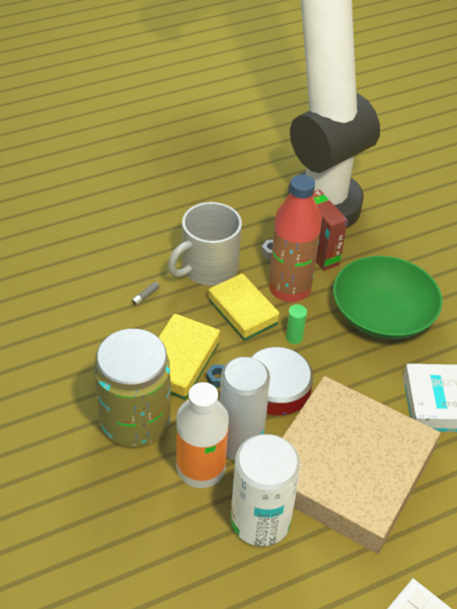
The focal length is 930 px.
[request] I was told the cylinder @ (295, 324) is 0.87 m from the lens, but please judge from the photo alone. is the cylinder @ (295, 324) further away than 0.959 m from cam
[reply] yes
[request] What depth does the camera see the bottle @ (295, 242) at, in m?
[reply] 1.182 m
